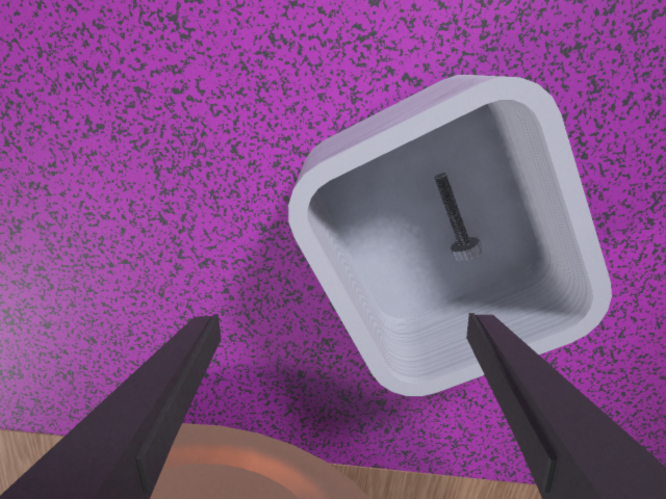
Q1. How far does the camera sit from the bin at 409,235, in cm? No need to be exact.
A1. 22

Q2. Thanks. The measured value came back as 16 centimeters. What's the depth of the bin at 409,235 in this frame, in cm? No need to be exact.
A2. 16

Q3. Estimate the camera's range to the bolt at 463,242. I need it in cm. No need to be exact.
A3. 15

